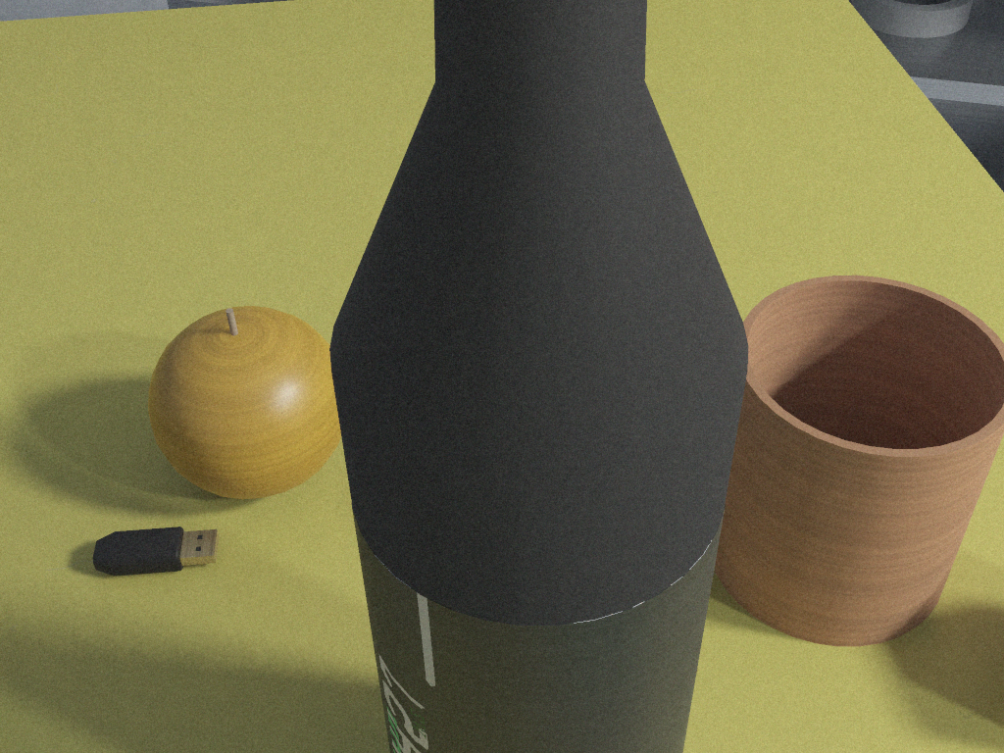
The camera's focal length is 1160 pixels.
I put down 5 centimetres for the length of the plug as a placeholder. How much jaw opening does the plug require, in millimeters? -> Approximately 16 millimeters.
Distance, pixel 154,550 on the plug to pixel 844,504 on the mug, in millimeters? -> Approximately 230 millimeters.
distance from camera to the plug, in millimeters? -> Approximately 402 millimeters.
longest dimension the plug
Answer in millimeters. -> Approximately 42 millimeters.
